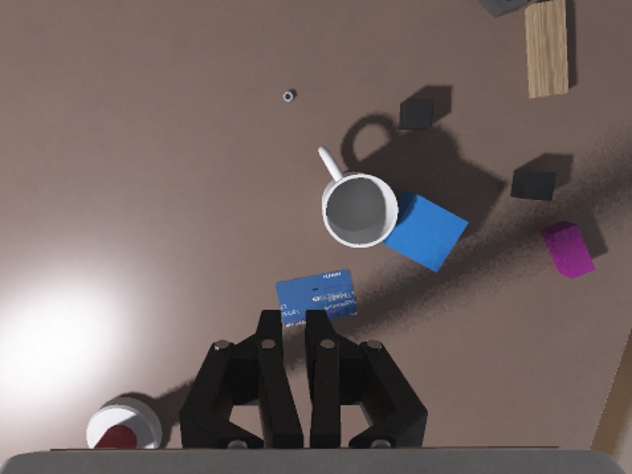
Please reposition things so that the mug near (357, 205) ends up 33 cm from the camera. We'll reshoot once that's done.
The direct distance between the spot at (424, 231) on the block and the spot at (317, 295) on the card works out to 14 cm.
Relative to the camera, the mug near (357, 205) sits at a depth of 47 cm.
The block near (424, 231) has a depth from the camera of 43 cm.
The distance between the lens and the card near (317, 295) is 50 cm.
